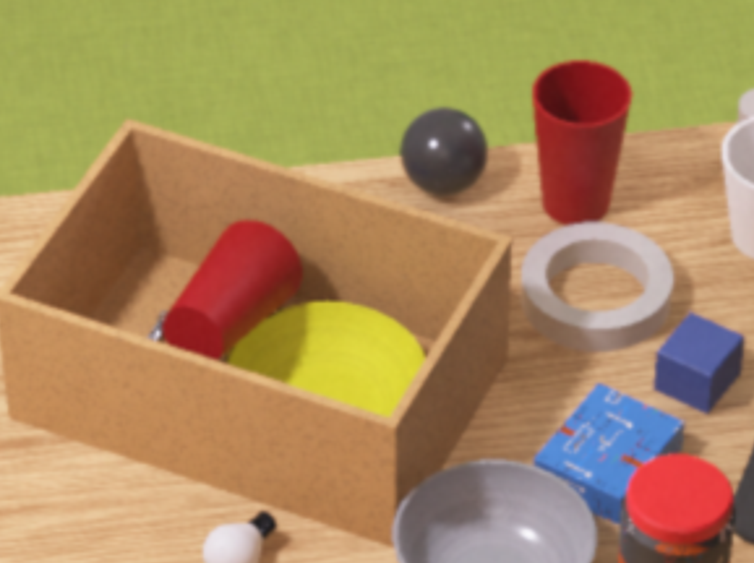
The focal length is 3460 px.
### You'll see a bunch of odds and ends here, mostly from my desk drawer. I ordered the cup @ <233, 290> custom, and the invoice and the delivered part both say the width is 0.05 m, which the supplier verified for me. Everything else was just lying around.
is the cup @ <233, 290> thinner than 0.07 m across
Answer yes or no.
yes

